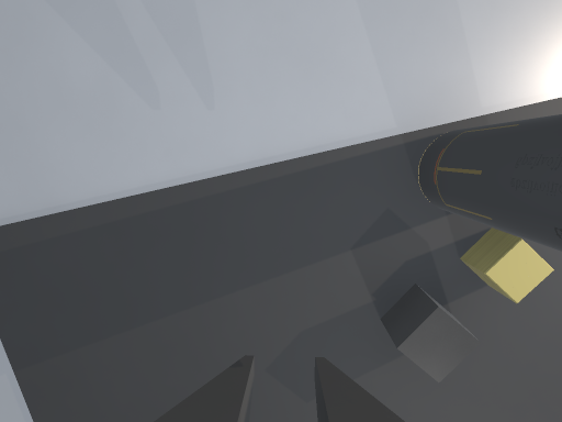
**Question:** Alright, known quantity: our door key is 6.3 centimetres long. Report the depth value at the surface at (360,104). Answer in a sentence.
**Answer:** It's roughly 21.1 centimetres from the lens.

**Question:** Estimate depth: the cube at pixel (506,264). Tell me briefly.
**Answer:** 19.4 centimetres from the camera.

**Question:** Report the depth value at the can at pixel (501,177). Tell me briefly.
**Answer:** Somewhere near 12.9 centimetres.

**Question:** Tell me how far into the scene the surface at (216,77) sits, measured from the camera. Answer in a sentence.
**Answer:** It's about 21 centimetres away.

